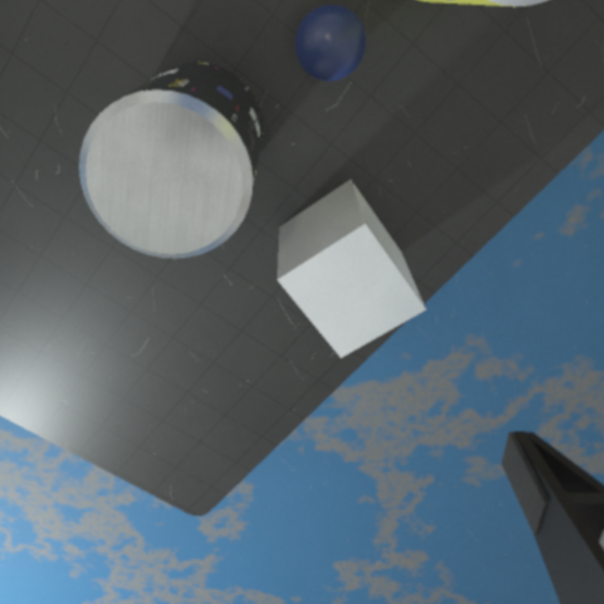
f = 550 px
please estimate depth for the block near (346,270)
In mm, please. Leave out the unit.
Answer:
289
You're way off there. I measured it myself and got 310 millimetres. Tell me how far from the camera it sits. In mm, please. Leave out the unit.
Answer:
310
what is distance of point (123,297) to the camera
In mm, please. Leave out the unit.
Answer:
406
